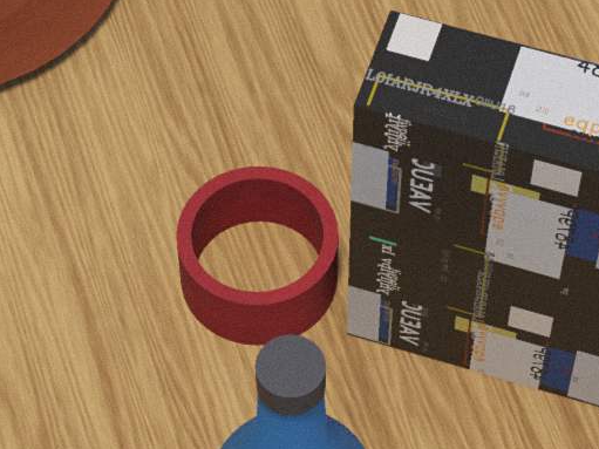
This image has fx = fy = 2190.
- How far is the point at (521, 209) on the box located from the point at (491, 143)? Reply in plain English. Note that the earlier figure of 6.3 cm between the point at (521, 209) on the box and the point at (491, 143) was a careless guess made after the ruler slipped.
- It's about 5.4 cm.
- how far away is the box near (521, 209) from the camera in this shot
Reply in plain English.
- It's 110.4 cm away.
